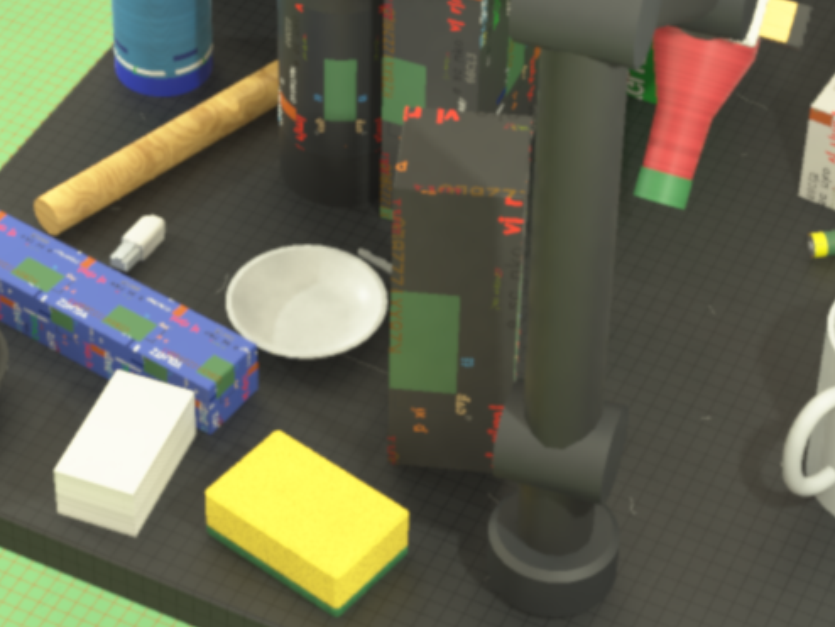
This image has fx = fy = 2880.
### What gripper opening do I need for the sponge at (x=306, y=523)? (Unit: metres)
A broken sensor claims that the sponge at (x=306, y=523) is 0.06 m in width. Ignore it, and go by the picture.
0.07 m, roughly.

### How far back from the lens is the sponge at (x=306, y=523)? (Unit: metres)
It's 1.52 m away.

